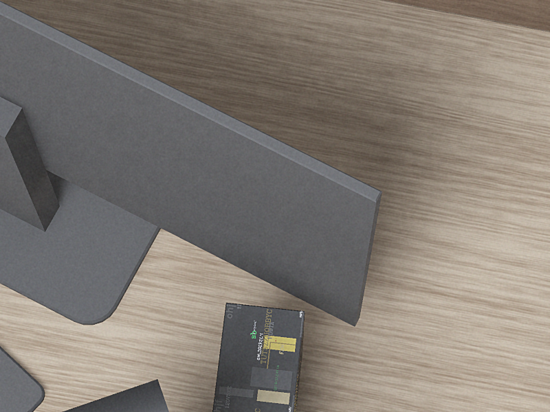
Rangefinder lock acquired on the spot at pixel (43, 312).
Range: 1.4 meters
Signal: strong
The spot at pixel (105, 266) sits 1.4 meters from the camera.
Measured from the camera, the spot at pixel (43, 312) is 1.4 meters away.
